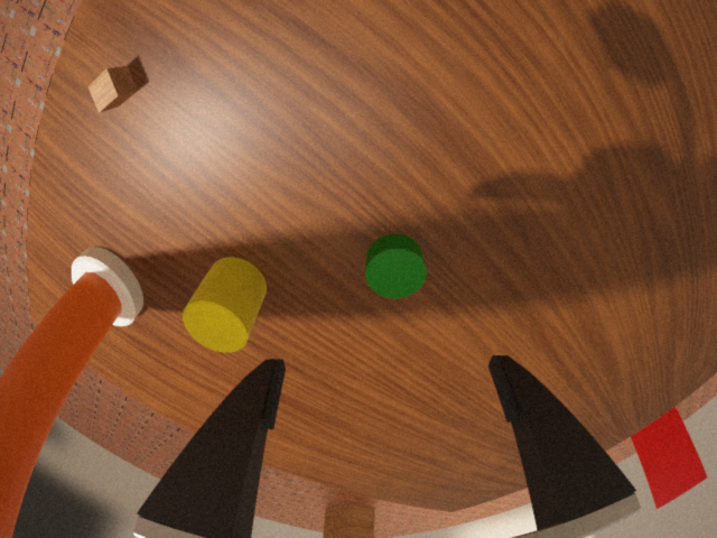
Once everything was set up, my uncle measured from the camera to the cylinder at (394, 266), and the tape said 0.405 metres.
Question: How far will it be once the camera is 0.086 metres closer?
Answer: 0.319 metres

